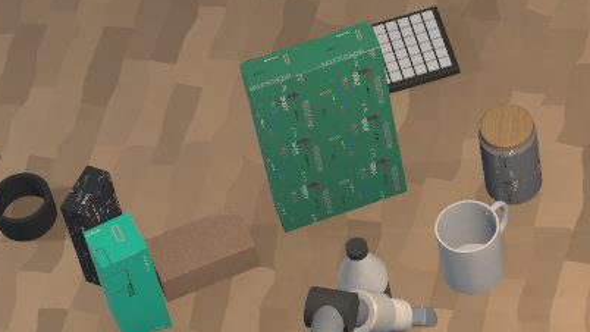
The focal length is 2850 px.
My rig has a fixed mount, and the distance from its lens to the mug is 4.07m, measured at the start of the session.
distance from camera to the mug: 4.07m
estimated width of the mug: 0.09m
